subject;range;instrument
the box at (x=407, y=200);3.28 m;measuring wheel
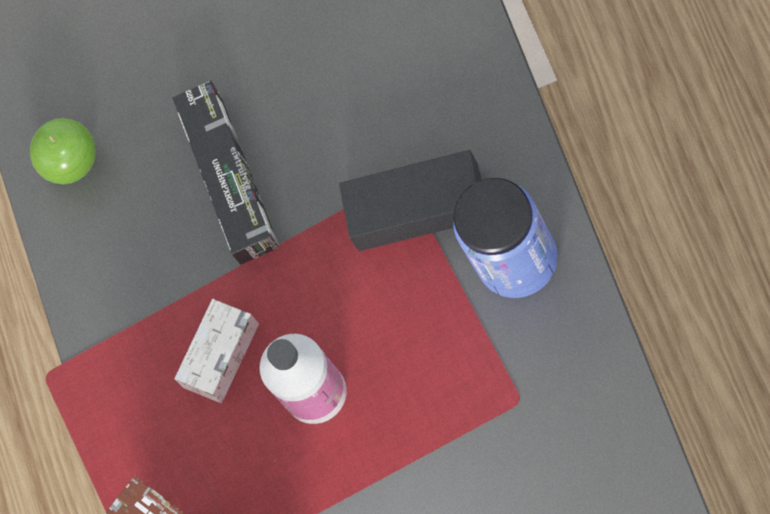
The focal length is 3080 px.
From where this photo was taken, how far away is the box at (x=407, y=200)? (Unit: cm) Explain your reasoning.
Depth ≈ 328.0 cm (from the question)
Answer: 328.0 cm
